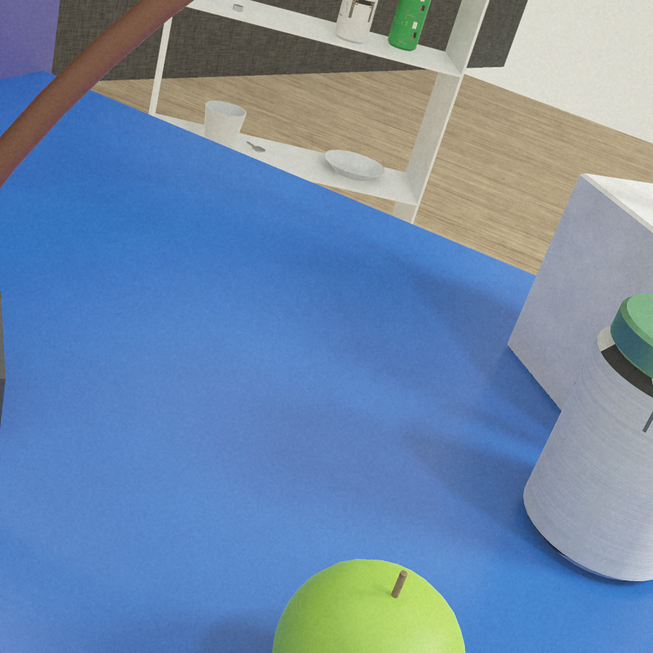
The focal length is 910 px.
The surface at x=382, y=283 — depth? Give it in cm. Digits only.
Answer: 63.4
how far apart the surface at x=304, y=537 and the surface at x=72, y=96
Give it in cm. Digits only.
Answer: 21
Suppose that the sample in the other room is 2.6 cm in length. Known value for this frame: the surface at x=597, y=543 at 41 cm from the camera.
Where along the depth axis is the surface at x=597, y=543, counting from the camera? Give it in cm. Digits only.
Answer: 41
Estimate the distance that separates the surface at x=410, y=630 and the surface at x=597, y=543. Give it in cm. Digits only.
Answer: 15.7
